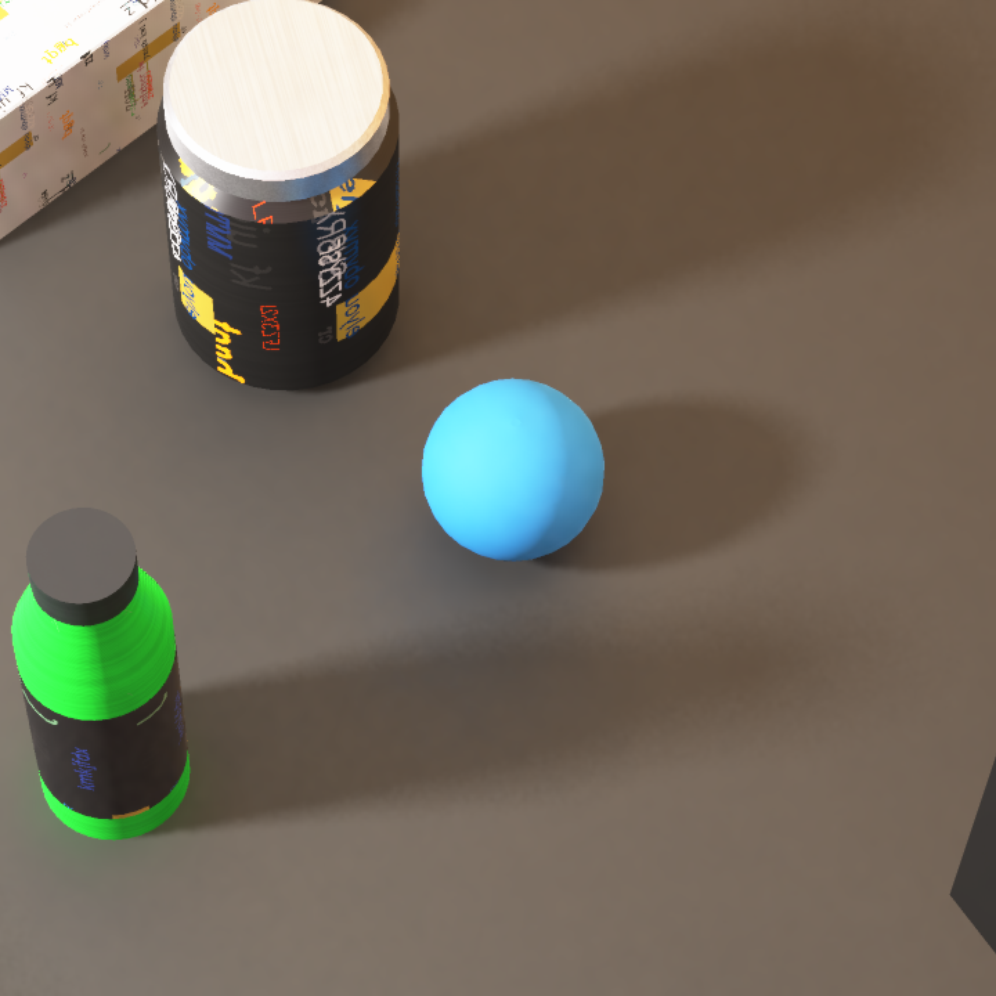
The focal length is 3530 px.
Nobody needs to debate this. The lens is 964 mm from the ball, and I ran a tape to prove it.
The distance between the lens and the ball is 964 mm.
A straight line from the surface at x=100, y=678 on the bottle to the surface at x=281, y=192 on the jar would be 148 mm long.
